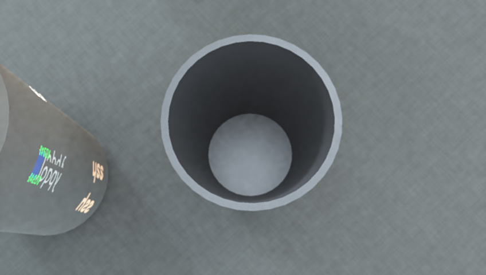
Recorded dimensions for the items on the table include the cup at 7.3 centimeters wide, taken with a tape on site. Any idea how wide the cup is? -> 7.3 centimeters.
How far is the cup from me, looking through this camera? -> 30.4 centimeters.
